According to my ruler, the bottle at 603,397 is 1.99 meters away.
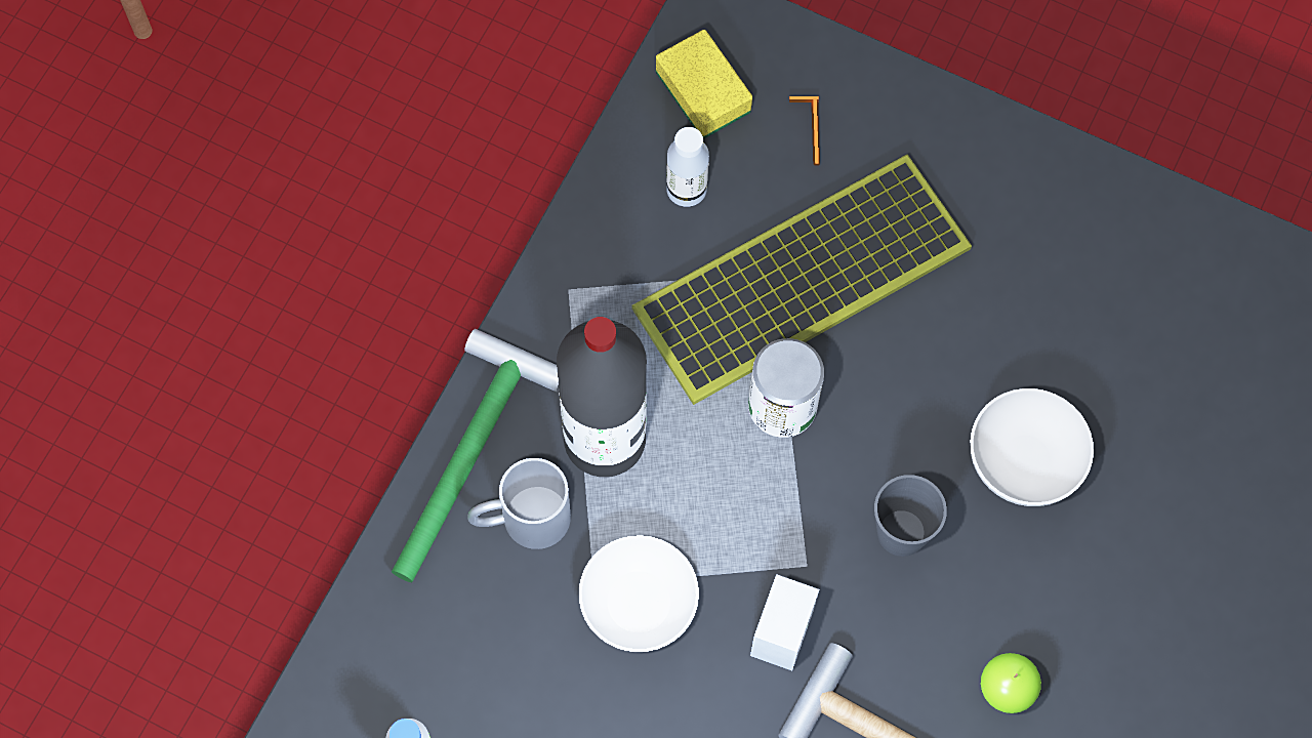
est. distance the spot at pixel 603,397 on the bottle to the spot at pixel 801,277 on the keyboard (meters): 0.34
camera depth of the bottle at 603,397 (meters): 1.99
